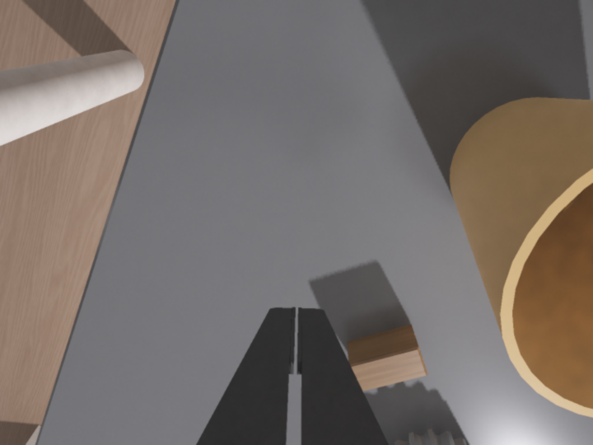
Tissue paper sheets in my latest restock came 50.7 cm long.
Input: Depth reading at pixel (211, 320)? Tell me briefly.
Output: The scene depth at pixel (211, 320) is 24.6 cm.
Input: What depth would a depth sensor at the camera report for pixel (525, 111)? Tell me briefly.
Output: Pixel (525, 111) sits 16.3 cm from the camera.
